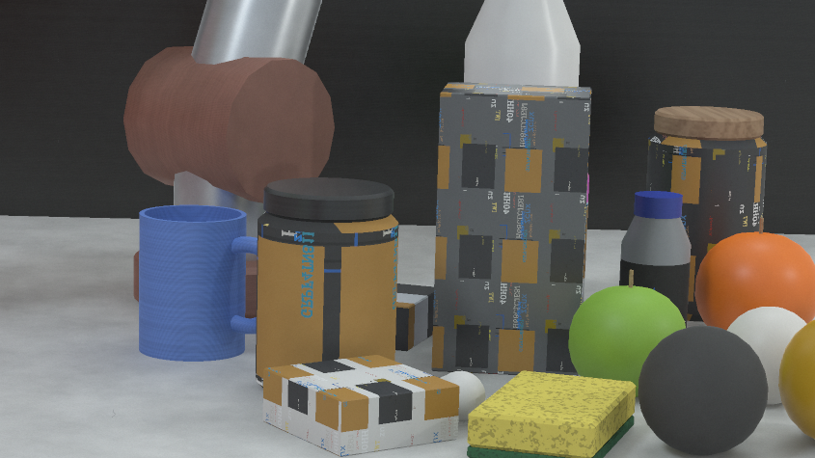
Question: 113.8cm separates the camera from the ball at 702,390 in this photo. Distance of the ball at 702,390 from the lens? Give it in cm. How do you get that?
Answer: Distance = 113.8 cm, as given
No estimate is needed, so the answer is 113.8 cm.
